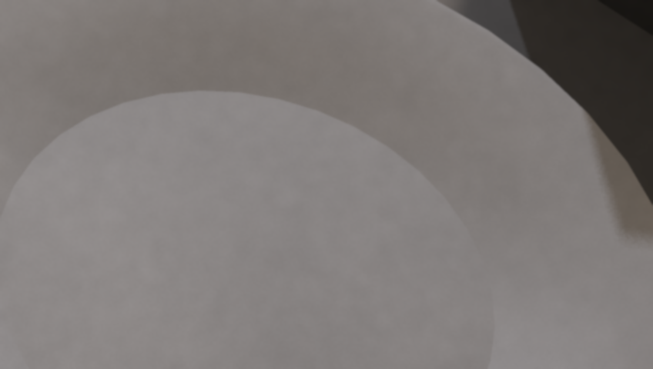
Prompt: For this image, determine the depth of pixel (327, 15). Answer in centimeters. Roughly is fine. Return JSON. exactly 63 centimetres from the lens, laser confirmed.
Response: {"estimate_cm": 63}

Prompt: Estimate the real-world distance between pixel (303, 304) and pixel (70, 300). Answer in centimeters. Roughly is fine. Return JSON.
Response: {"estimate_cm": 8}

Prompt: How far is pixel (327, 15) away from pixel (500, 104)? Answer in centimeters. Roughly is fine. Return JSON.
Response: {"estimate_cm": 7}

